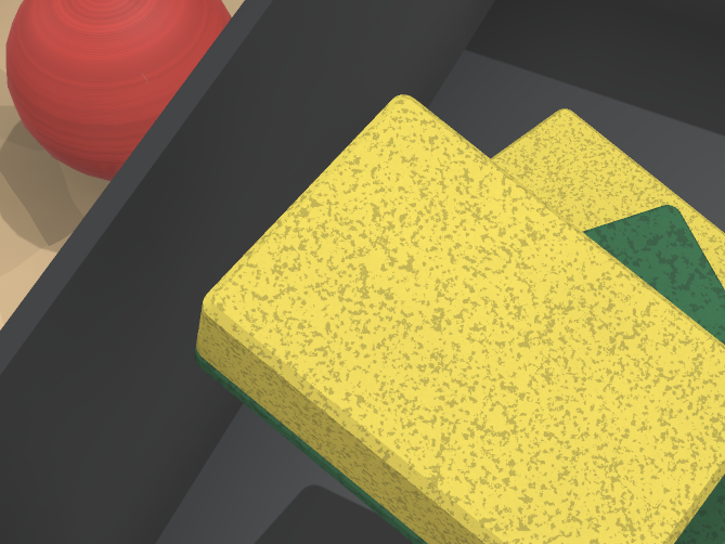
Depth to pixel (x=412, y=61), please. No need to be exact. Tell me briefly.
The range from the camera to pixel (x=412, y=61) is 0.49 metres.
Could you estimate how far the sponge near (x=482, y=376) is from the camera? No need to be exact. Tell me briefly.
The distance from the camera to the sponge near (x=482, y=376) is 0.33 metres.
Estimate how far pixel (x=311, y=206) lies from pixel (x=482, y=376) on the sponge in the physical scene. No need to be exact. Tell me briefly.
Measured in 3D, the distance from pixel (x=482, y=376) on the sponge to pixel (x=311, y=206) is 0.05 metres.
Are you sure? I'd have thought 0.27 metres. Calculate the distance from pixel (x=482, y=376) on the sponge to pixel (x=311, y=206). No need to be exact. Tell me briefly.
Going straight from pixel (x=482, y=376) on the sponge to pixel (x=311, y=206) covers 0.05 metres.
